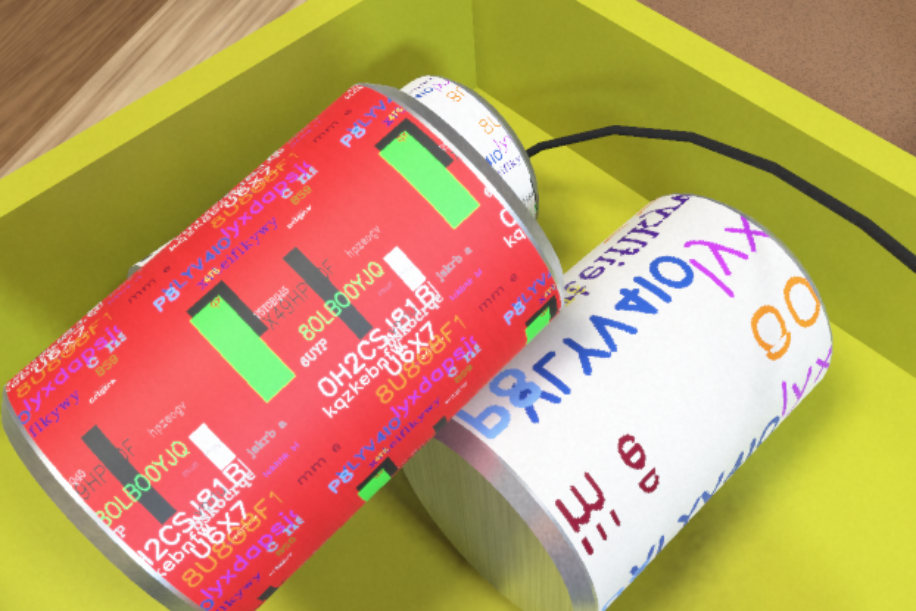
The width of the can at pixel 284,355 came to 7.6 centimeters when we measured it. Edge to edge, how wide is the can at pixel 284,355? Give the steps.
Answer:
Physical size = 7.6 cm, as given
Answer: 7.6 cm
